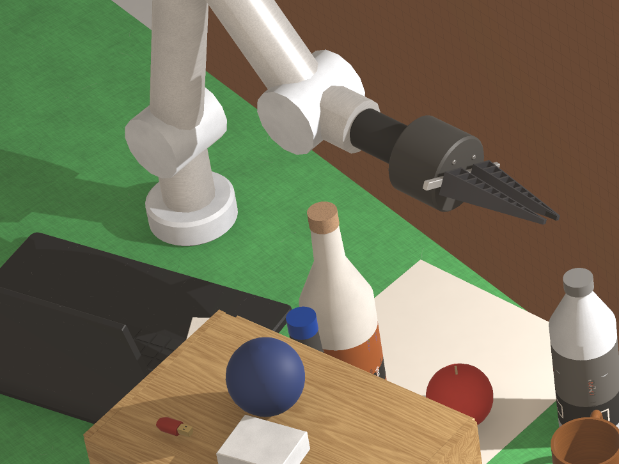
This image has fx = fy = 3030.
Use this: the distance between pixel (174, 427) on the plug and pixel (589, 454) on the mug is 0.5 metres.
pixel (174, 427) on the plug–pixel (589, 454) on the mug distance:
0.5 metres
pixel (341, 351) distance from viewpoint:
3.1 metres
